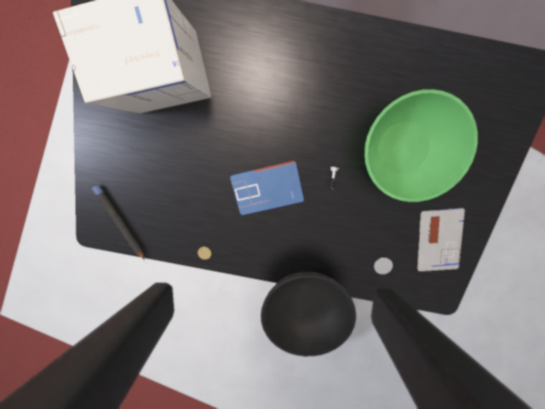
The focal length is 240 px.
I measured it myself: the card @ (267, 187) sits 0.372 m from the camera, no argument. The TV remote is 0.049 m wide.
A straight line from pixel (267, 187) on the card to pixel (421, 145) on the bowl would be 0.227 m long.
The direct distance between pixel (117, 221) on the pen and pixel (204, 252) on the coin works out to 0.144 m.
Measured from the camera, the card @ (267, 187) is 0.372 m away.
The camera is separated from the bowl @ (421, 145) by 0.345 m.
